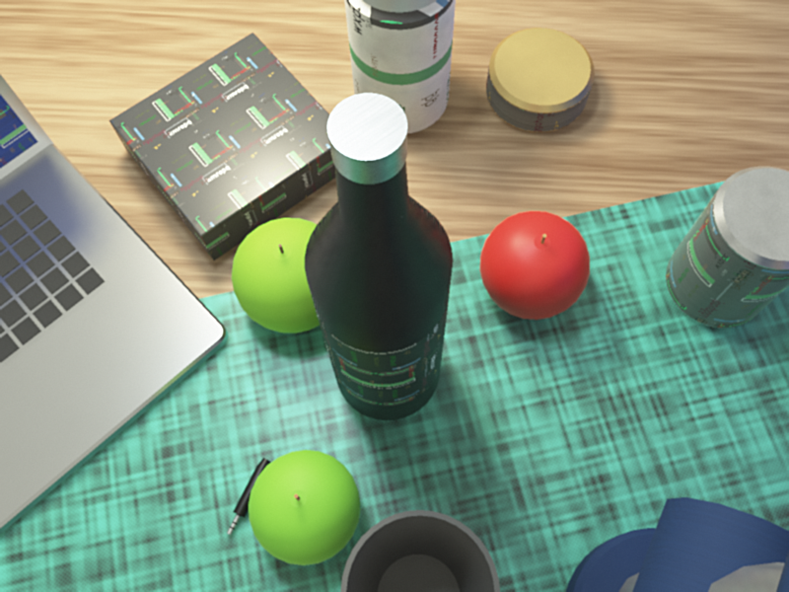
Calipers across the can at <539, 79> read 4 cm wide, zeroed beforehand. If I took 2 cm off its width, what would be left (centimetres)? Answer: 2 cm.
